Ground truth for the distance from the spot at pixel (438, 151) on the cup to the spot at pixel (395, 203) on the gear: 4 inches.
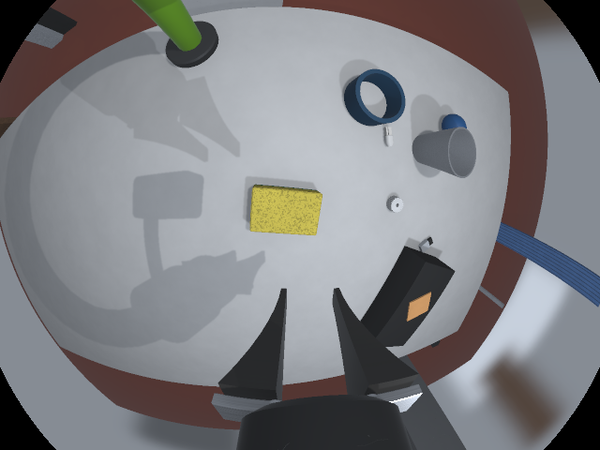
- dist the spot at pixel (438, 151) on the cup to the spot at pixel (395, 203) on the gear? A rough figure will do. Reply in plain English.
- The Euclidean distance from the spot at pixel (438, 151) on the cup to the spot at pixel (395, 203) on the gear measures 4 inches.
